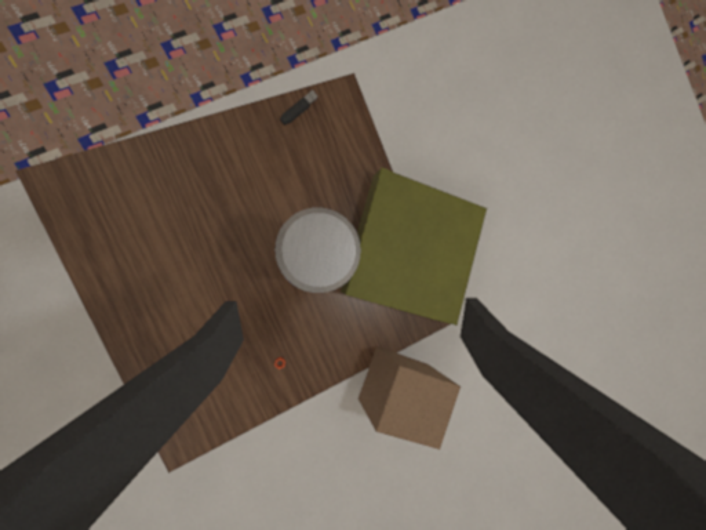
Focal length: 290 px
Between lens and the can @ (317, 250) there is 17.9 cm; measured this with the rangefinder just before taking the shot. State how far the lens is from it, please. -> 17.9 cm.
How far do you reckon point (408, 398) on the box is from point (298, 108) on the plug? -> ~29.9 cm.
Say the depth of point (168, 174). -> ~28.1 cm.
